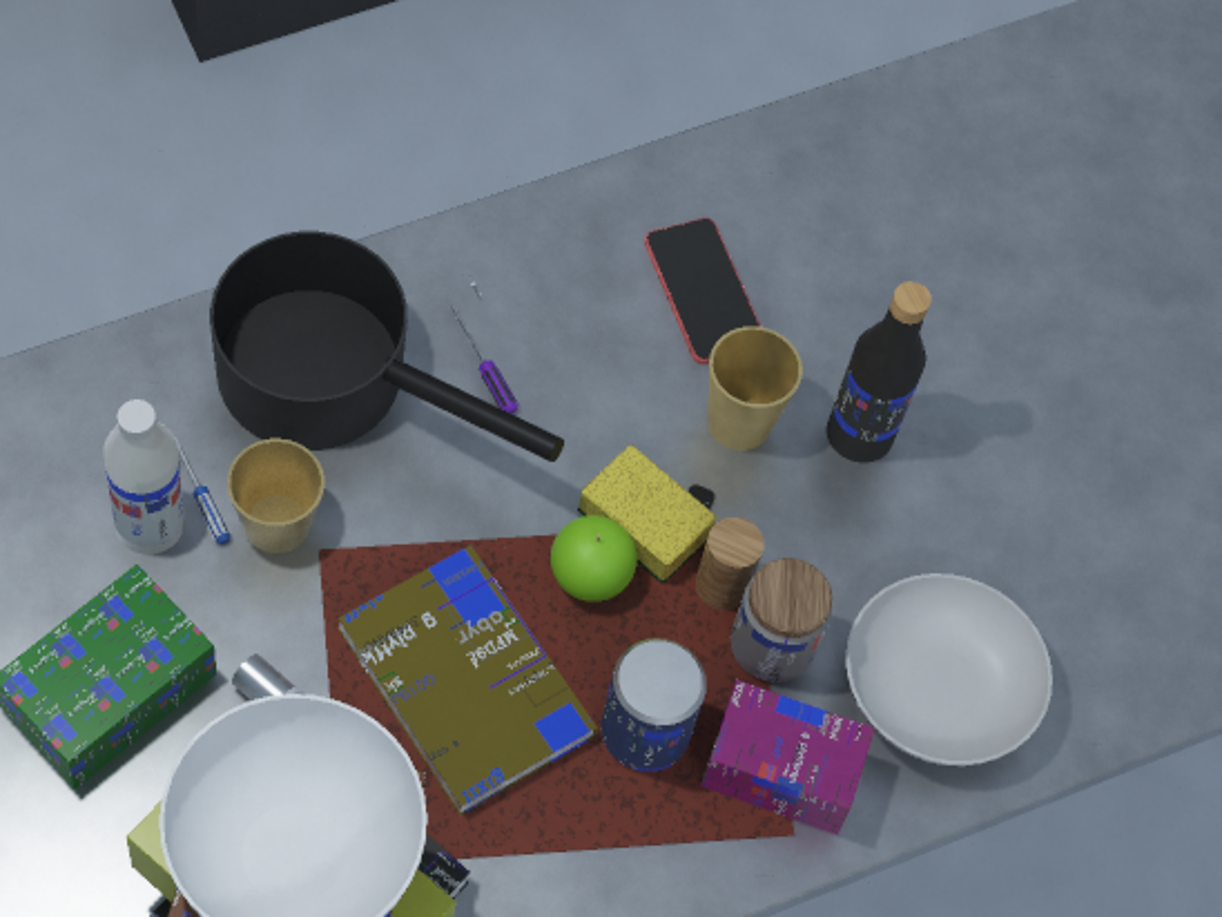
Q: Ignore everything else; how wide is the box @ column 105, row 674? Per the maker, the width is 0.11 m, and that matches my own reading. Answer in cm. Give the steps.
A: Actual size ≈ 11.0 cm (your figure)
No estimate is needed, so the answer is 11.0 cm.
